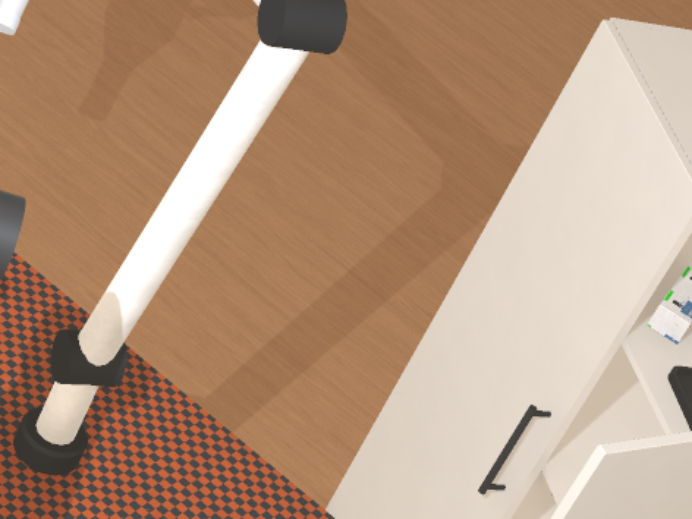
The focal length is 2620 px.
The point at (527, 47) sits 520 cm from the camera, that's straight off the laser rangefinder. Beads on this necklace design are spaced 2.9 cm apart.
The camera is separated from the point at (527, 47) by 520 cm.
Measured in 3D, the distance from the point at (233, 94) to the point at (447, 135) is 246 cm.
